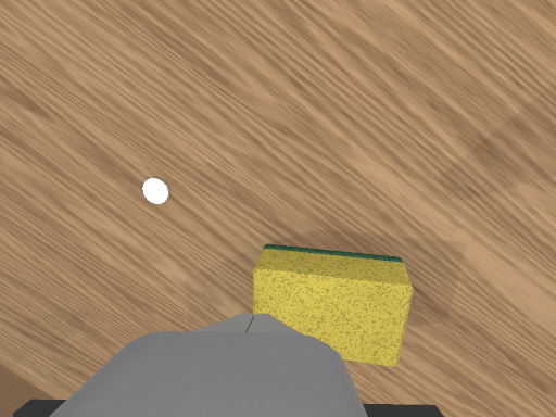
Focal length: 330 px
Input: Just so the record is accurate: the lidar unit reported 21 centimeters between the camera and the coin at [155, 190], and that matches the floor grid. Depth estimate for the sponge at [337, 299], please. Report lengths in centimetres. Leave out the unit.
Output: 17.9
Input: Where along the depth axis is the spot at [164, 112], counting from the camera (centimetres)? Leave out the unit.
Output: 19.3
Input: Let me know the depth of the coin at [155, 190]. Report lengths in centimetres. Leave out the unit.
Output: 21
